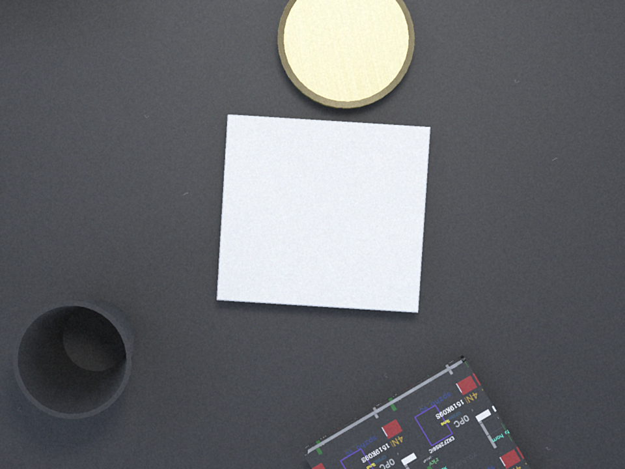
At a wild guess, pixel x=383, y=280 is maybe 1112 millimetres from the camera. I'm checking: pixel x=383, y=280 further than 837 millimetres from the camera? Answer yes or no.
yes
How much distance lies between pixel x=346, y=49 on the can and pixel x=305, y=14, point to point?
33 millimetres
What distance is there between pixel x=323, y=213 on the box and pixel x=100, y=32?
185 millimetres
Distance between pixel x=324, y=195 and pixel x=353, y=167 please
25 millimetres
